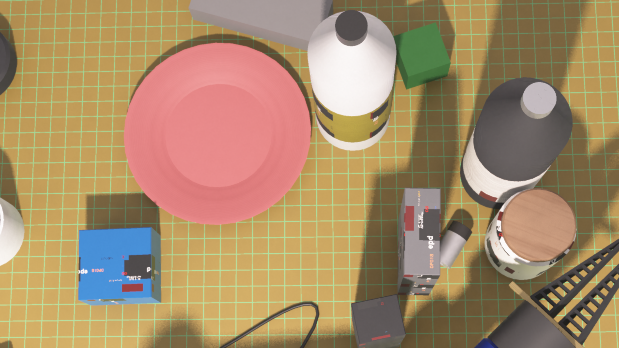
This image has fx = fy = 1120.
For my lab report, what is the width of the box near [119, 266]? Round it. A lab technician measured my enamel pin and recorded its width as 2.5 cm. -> About 9 cm.
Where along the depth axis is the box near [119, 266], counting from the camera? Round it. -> About 124 cm.
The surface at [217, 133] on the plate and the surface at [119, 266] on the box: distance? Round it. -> About 20 cm.
